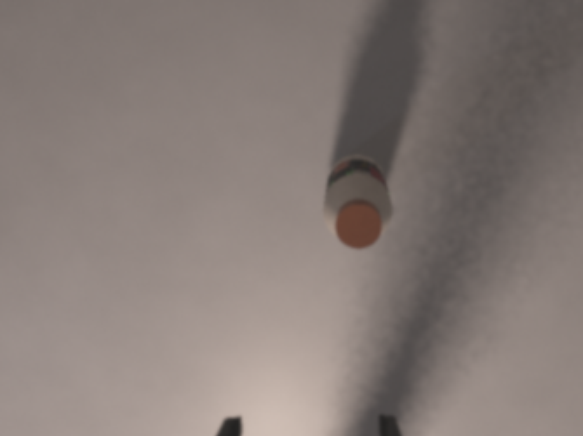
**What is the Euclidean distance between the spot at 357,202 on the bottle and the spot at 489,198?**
15.4 cm

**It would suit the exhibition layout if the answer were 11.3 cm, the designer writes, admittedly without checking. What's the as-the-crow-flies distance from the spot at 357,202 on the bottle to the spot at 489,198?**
15.4 cm

